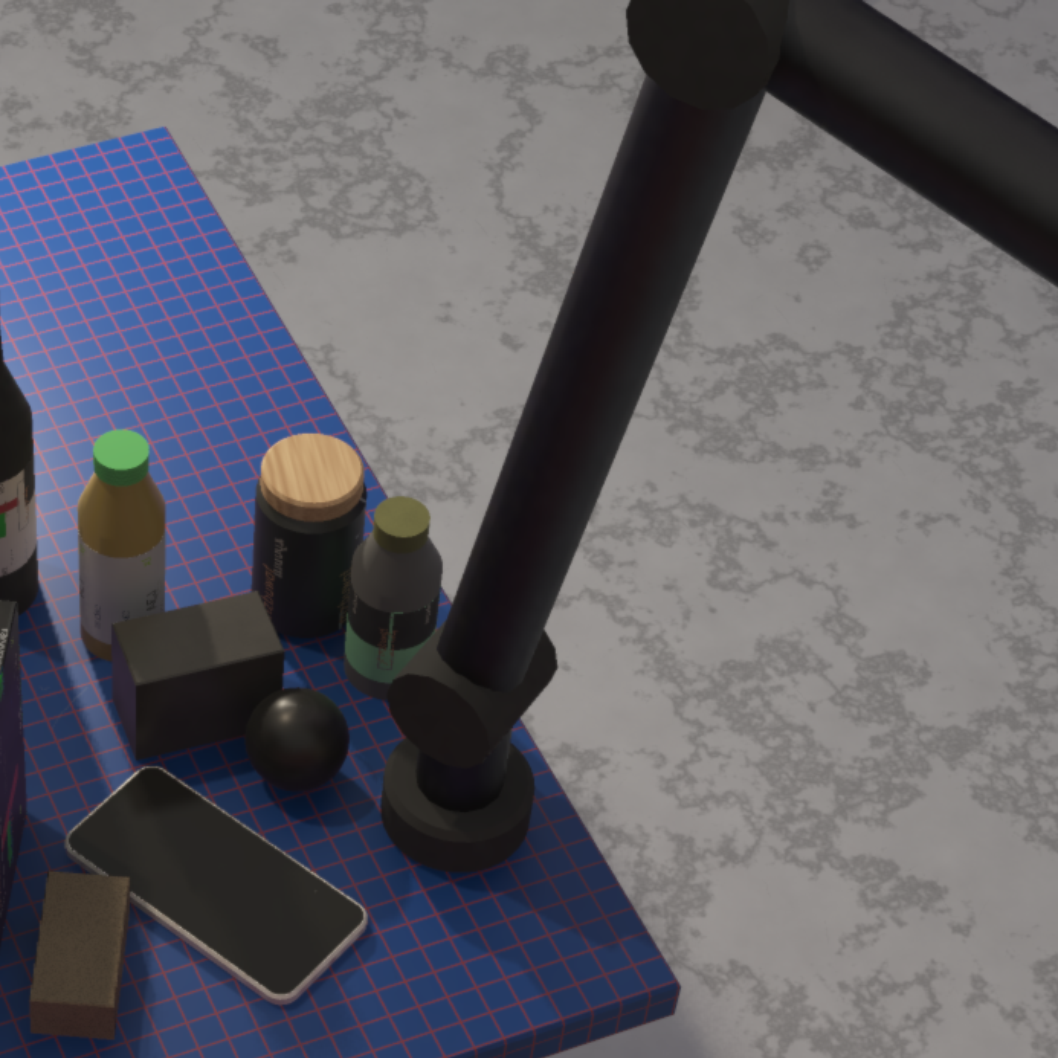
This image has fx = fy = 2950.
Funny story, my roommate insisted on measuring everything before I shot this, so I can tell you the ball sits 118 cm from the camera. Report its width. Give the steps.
Distance from the camera ≈ 118.0 cm (your figure)
Edge pixels: (260, 702), (334, 776)
Size in the image = √((334 - 260)² + (776 - 702)²) = 105 px
Real size = distance from the camera × size in the image / focal length = 118.0 × 105 / 2950 = 4.2 cm
